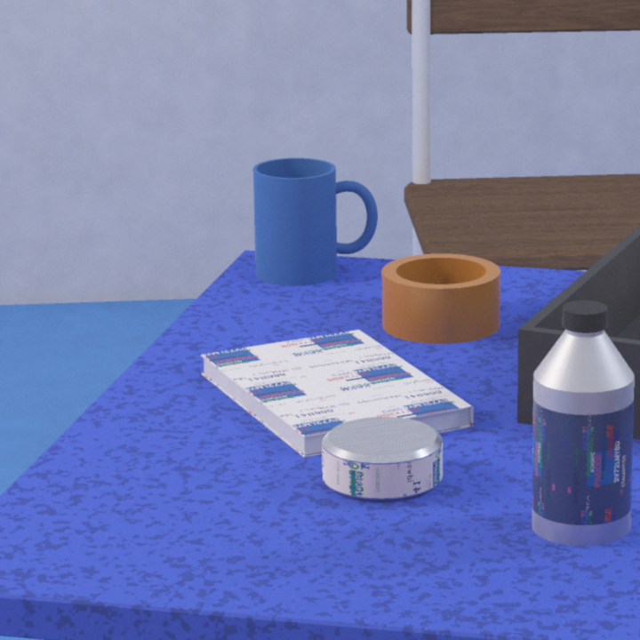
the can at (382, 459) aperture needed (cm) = 8
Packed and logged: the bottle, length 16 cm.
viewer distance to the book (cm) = 188
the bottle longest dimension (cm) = 16
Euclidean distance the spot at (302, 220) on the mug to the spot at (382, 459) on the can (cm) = 50
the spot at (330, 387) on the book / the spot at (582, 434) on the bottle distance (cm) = 32
